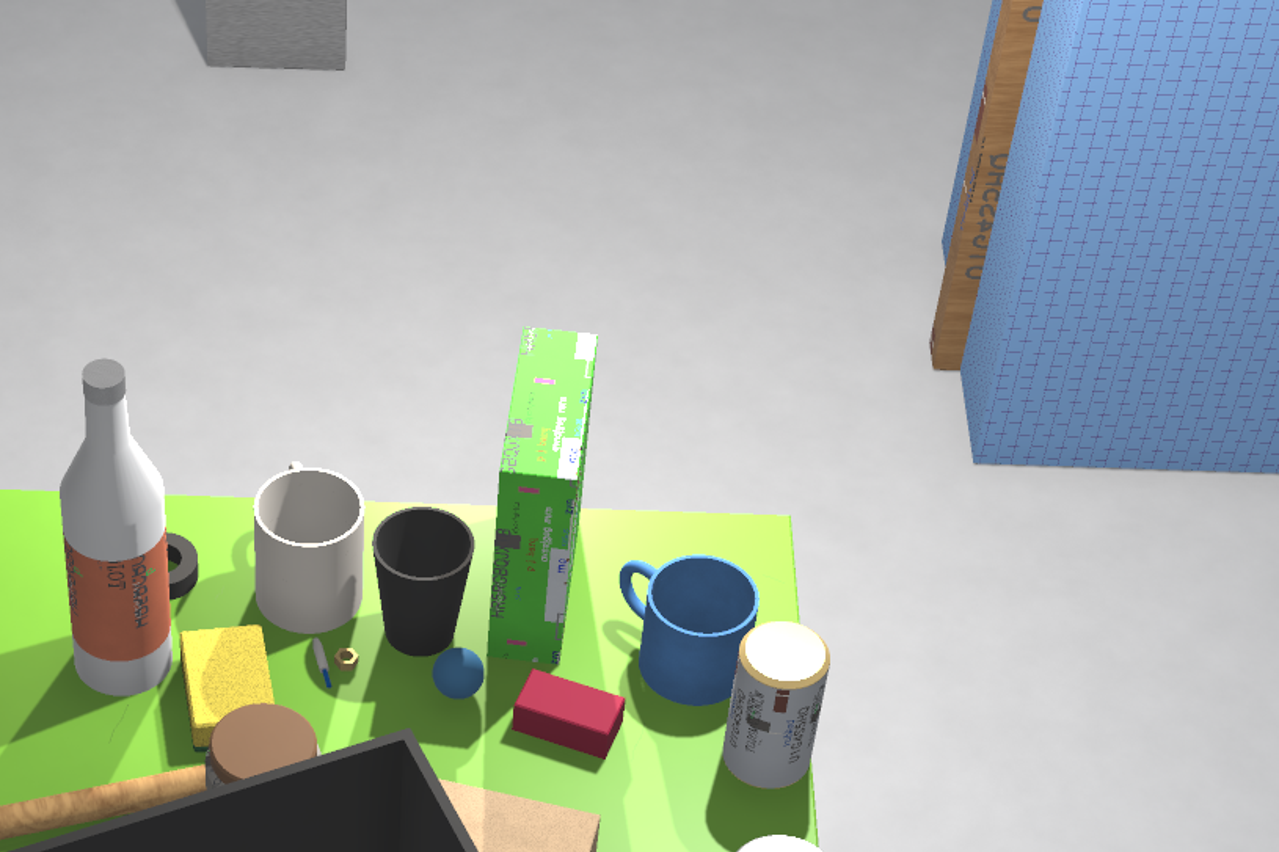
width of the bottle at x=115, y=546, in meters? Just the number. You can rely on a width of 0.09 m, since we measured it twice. 0.09
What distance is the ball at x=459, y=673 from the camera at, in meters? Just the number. 2.74
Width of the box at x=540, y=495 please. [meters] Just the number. 0.07
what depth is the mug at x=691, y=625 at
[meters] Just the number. 2.83
